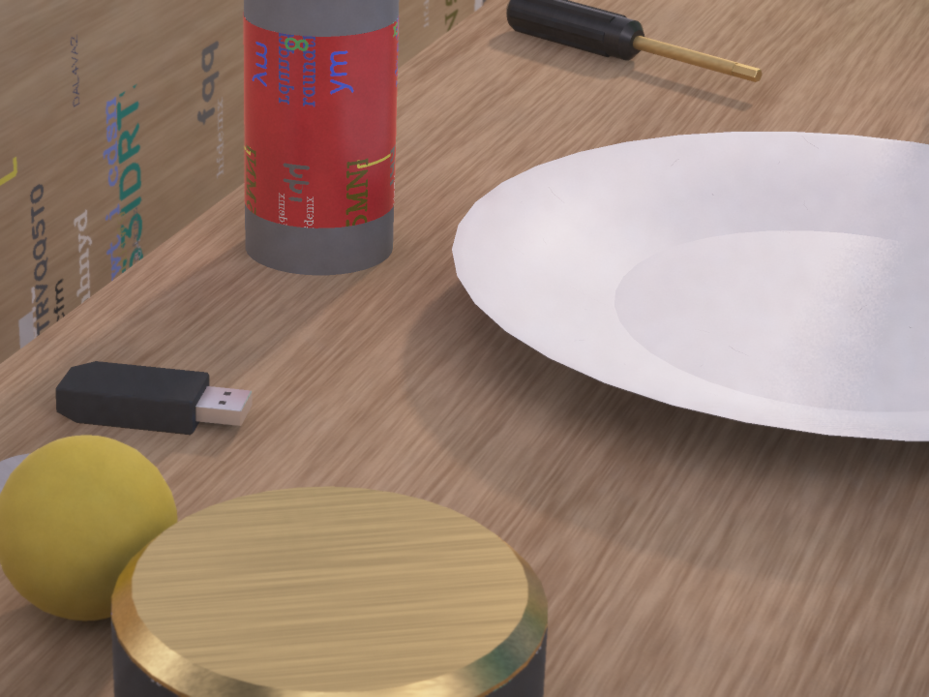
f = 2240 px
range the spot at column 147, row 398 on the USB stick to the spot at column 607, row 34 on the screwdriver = 34.4cm.
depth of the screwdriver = 84.4cm.
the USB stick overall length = 5cm.
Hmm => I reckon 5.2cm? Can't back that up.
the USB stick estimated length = 5cm.
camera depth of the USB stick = 56.5cm.
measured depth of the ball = 46.5cm.
